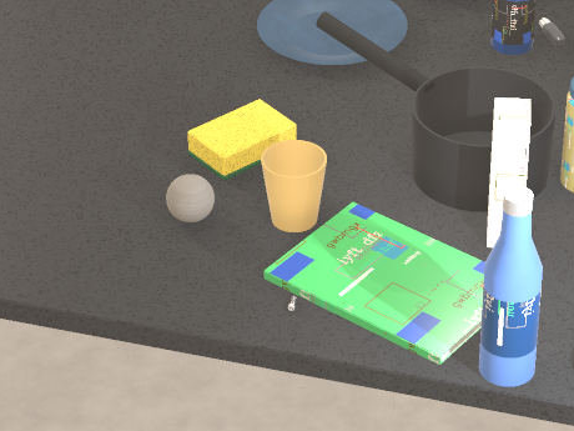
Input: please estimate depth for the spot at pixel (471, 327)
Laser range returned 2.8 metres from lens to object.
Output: It's 2.8 metres, as stated.
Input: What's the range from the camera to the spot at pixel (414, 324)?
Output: The depth is 2.81 metres.
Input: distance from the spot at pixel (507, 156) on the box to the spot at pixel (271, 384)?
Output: Straight line: 1.44 metres.
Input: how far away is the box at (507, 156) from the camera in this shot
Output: The depth is 2.86 metres.
